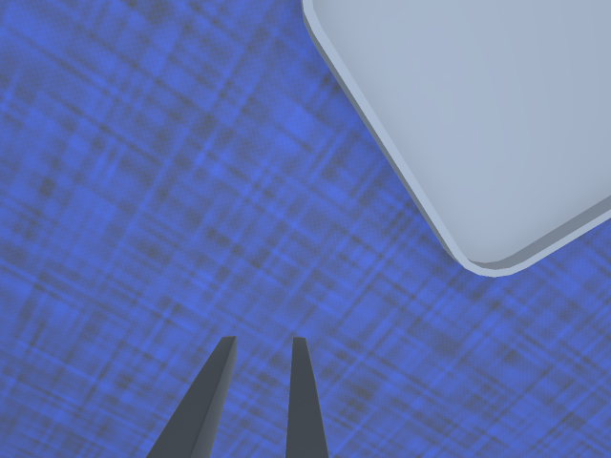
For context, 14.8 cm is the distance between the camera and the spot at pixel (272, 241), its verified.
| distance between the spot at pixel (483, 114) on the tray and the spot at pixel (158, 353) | 18.6 cm |
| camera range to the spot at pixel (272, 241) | 14.8 cm |
